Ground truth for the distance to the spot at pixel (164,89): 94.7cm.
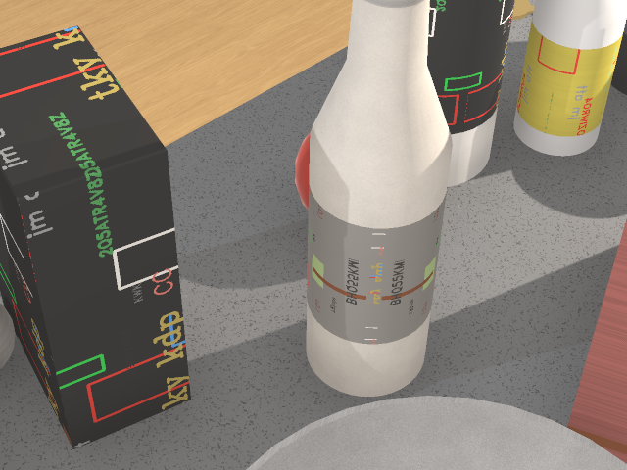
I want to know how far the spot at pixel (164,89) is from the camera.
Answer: 94.7cm
